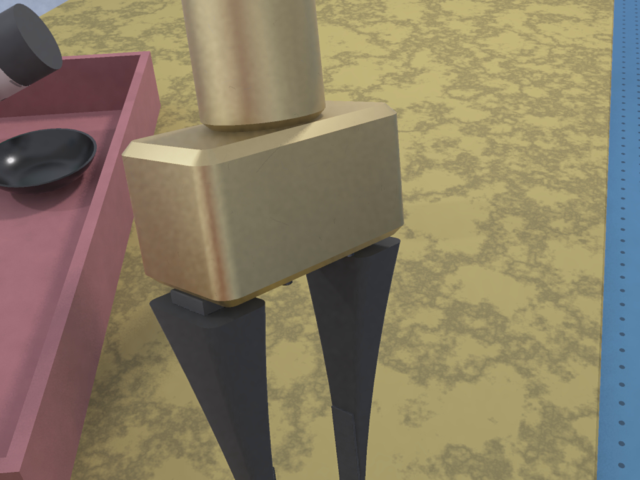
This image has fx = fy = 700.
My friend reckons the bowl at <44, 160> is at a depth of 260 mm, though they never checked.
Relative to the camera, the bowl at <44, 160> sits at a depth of 800 mm.
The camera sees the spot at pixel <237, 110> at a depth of 246 mm.
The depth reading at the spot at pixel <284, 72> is 244 mm.
